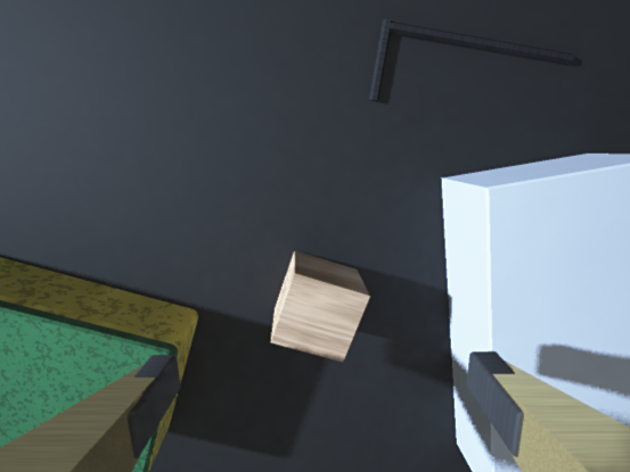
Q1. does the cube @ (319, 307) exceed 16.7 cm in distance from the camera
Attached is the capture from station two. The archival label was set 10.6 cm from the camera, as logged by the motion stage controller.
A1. nope

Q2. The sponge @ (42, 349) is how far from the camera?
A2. ~12.7 cm

